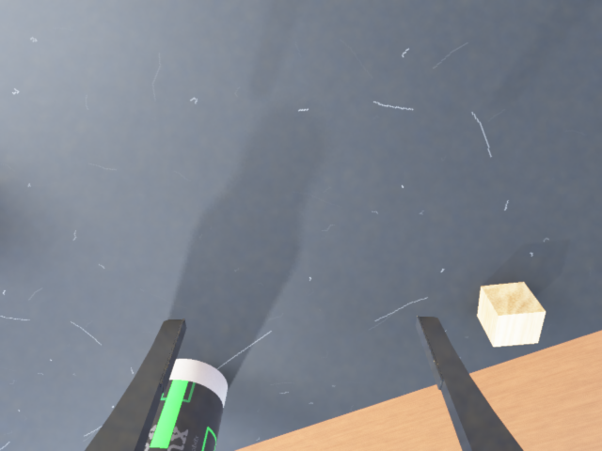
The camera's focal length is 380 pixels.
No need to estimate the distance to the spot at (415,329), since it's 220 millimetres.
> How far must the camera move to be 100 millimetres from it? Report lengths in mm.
120 millimetres
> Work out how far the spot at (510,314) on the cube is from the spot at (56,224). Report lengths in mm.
About 224 millimetres
